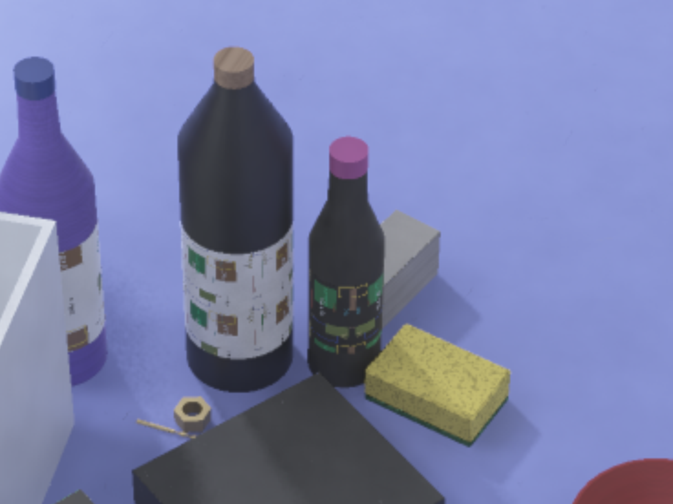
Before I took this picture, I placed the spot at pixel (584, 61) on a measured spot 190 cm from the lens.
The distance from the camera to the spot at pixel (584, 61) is 190 cm.
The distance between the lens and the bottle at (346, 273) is 156 cm.
